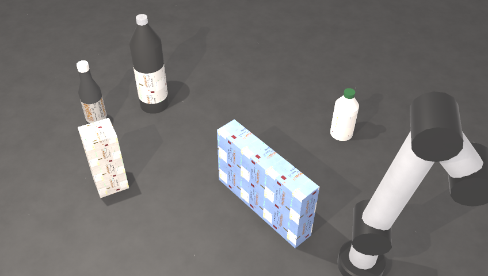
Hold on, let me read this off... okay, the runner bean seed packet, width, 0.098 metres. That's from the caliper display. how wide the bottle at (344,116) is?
0.06 metres.

